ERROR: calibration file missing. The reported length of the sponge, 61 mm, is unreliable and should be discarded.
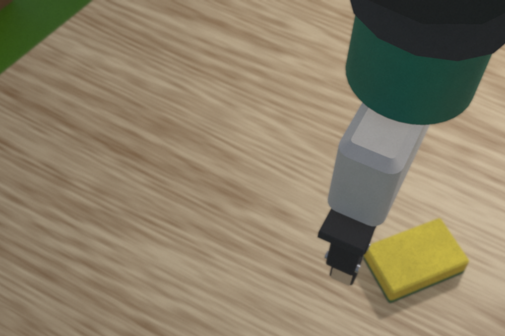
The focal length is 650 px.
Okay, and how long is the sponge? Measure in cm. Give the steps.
Depth ≈ 66.2 cm
Endpoints: (373, 276), (456, 242)
Size in the image = √((456 − 373)² + (276 − 242)²) = 90 px
Physical size = depth × size in the image / focal length = 66.2 × 90 / 650 = 9.2 cm
